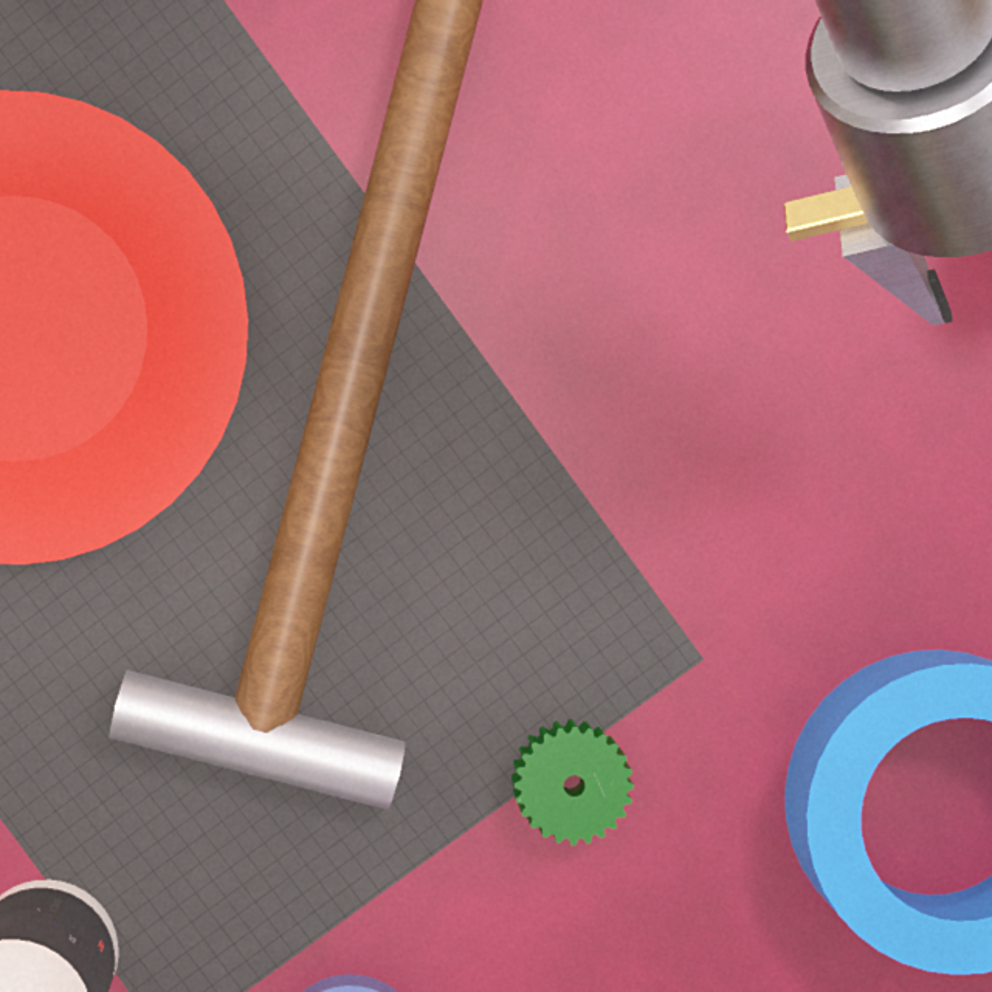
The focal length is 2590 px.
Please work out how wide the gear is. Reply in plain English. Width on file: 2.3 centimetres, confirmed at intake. For the gear, the width is 2.3 centimetres.
